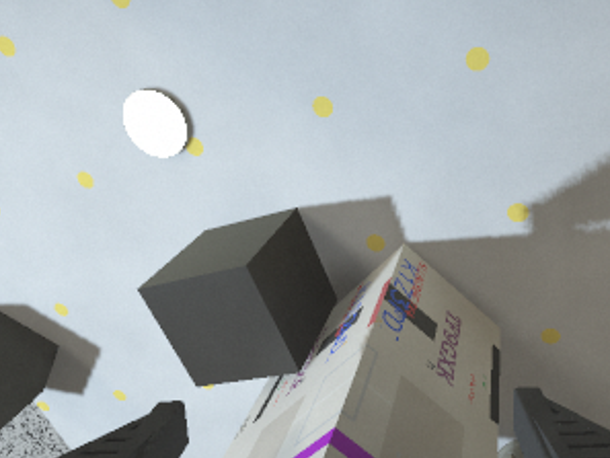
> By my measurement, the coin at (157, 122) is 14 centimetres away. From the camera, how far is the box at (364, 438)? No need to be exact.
8 centimetres.
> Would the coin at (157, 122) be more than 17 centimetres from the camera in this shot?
no
